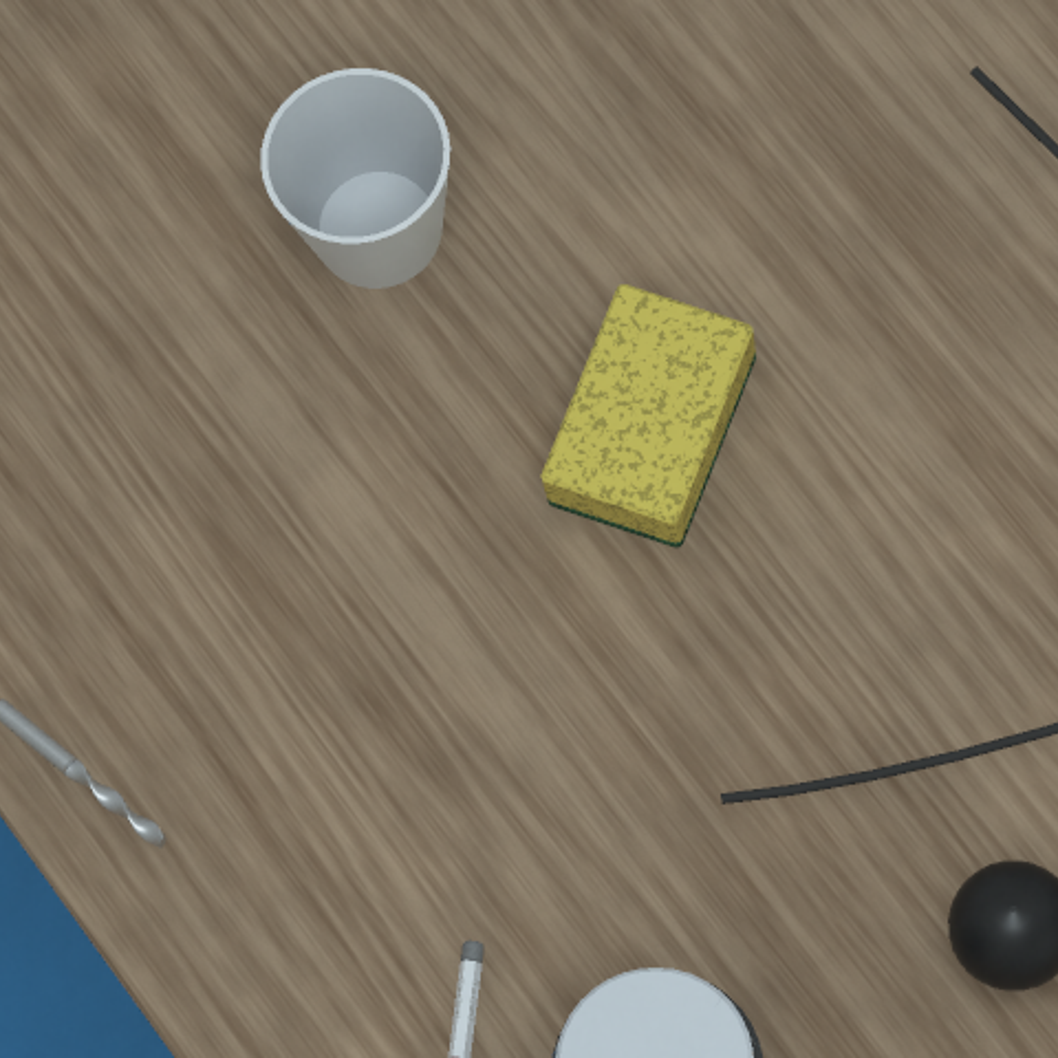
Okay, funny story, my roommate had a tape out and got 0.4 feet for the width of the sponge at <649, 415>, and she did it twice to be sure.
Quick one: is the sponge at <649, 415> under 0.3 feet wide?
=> No.
